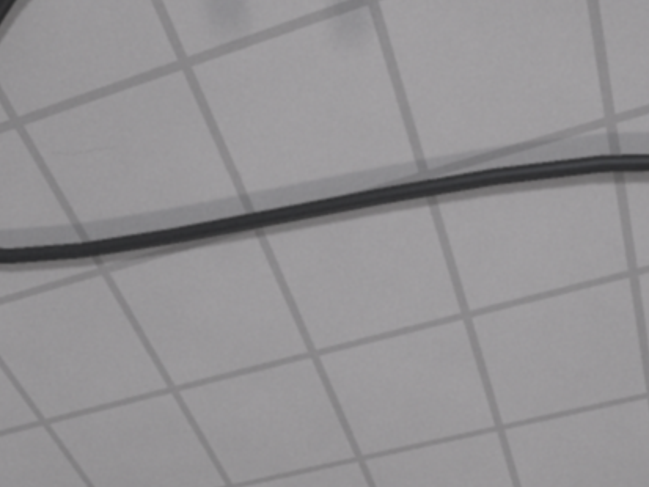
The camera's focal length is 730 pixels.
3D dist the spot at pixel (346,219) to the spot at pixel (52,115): 6 cm
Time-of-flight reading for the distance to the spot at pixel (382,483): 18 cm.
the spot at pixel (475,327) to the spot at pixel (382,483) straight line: 5.2 cm
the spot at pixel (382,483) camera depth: 18 cm
